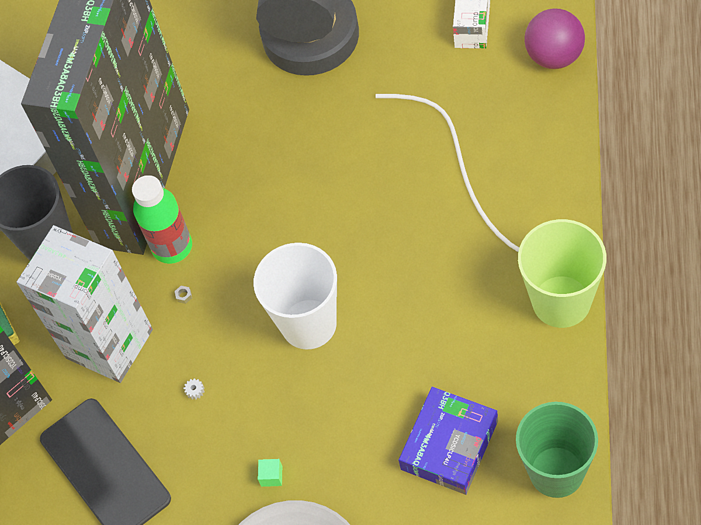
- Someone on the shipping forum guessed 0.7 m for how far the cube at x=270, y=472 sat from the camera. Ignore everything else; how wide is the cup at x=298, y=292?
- That'd be about 0.08 m.
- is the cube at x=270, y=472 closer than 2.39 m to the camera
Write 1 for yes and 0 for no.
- 1
